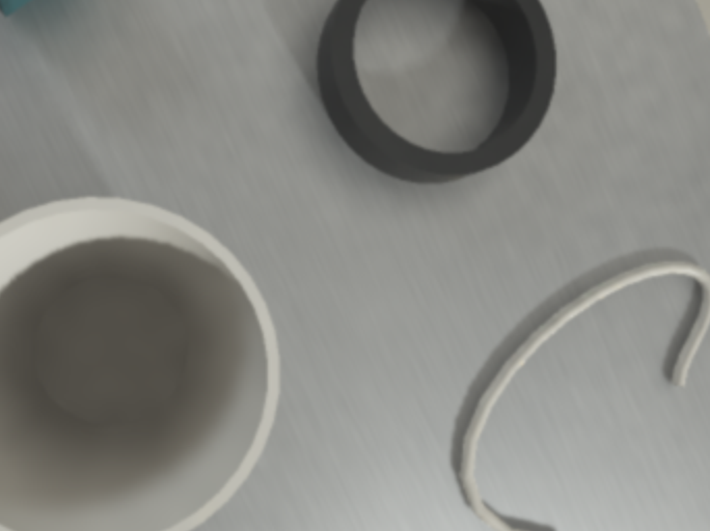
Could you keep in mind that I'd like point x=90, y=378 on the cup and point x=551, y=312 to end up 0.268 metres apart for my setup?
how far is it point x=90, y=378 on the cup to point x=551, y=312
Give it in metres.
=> 0.192 metres.
